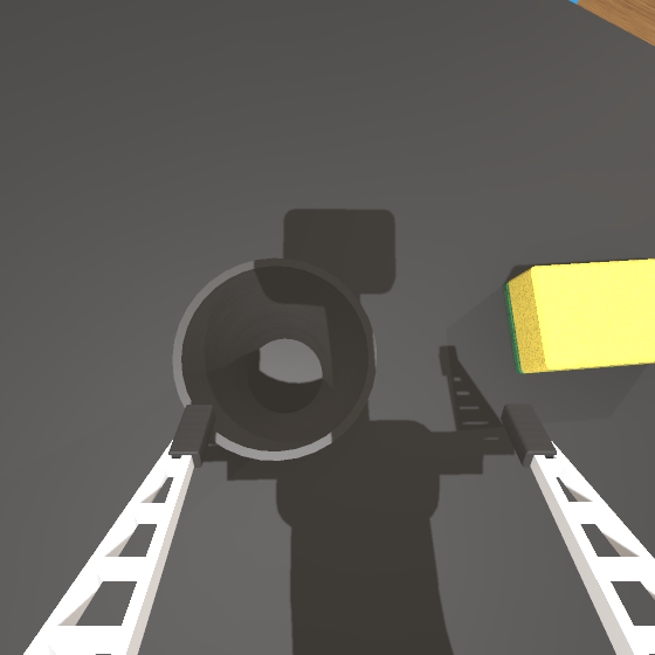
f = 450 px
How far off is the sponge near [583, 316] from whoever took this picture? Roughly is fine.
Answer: 0.25 meters
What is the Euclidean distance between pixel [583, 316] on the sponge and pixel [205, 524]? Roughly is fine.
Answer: 0.24 meters
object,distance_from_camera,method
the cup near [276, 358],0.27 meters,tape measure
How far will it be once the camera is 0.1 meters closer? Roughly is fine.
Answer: 0.17 meters
